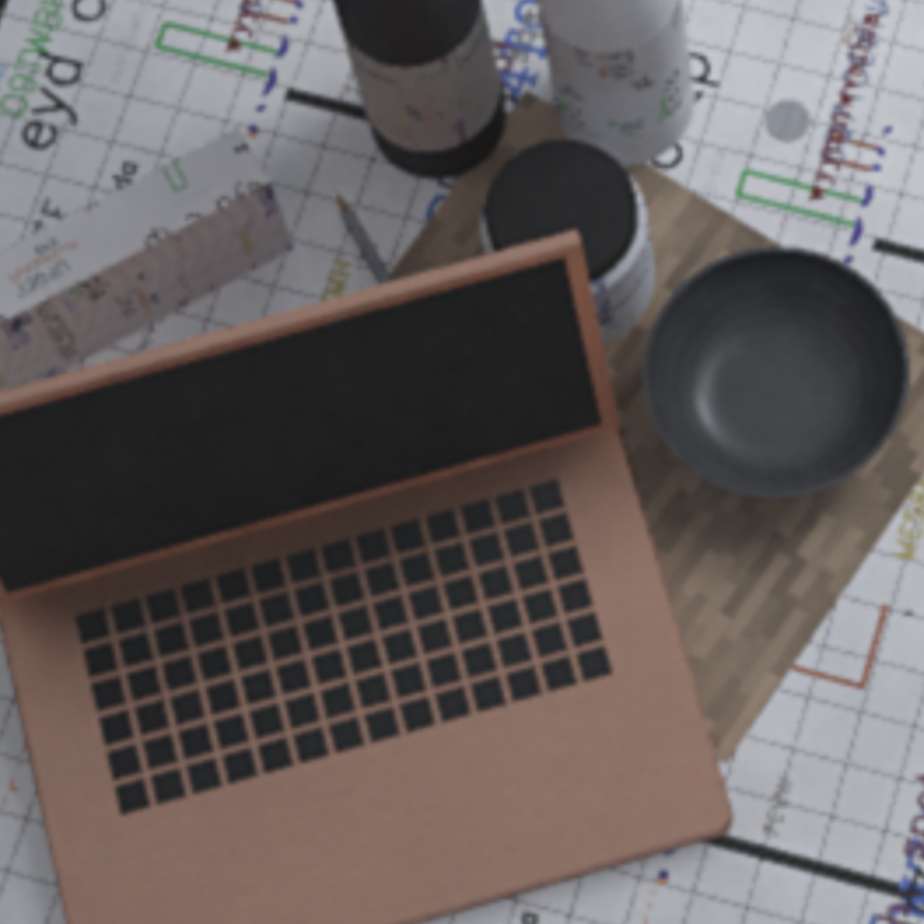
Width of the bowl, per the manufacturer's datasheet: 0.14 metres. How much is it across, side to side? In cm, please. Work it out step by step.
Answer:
Actual size = 14.0 cm (as stated)
So the width is 14.0 cm.
